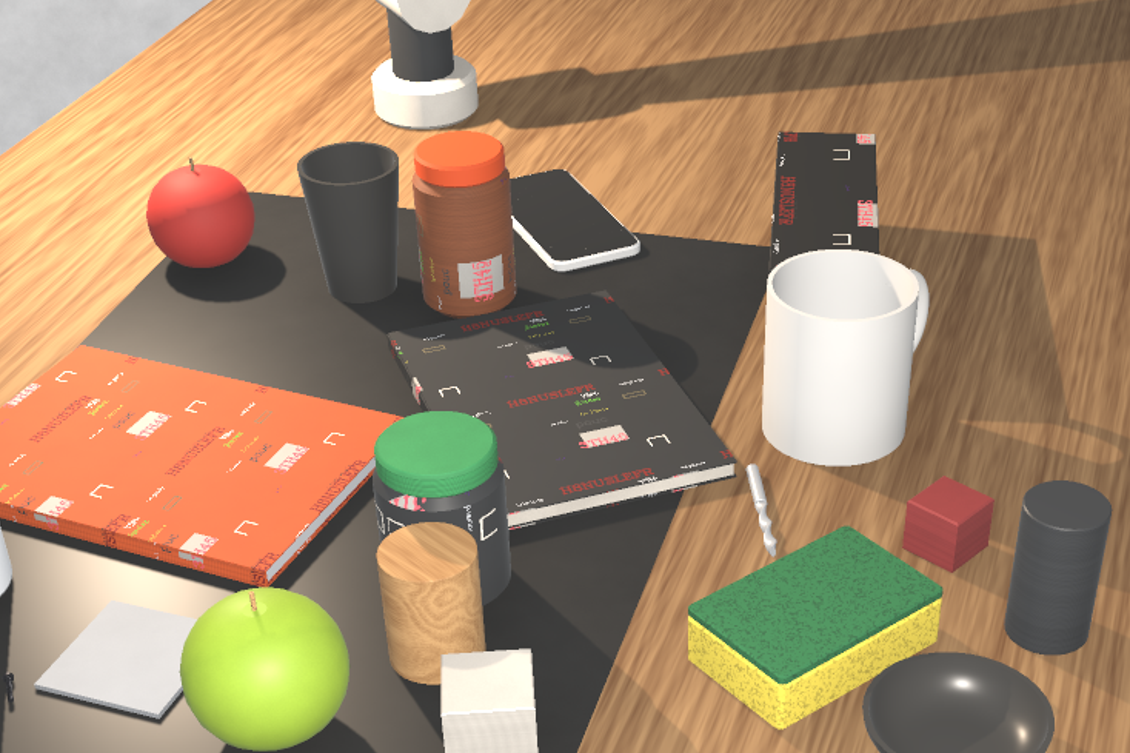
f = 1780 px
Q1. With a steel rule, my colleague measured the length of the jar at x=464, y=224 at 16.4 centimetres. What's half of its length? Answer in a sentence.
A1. That would be 8.2 centimetres.

